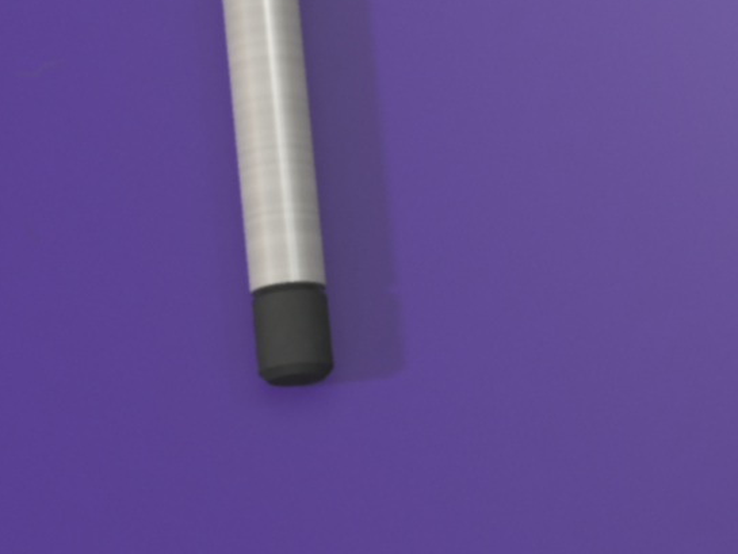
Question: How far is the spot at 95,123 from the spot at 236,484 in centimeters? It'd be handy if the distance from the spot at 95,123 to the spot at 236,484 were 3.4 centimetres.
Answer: 4.4 centimetres

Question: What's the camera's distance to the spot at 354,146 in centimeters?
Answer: 78.4 centimetres

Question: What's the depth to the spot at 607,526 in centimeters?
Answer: 77.4 centimetres

